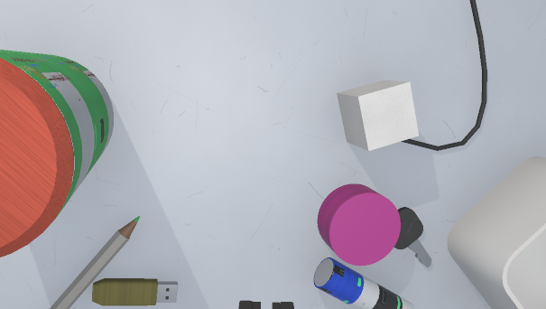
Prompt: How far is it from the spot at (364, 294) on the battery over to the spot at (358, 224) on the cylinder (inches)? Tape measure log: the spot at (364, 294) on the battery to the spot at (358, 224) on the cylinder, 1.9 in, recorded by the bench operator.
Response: 1.9 in

